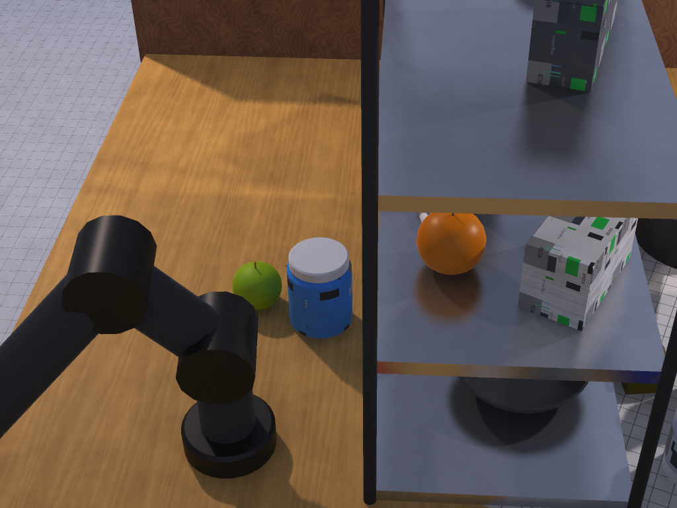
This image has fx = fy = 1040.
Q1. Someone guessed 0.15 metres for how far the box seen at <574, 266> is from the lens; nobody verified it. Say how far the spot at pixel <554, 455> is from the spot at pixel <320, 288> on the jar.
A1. 0.328 metres

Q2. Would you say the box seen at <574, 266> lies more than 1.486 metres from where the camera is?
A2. no

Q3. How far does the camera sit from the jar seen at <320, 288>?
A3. 1.228 metres

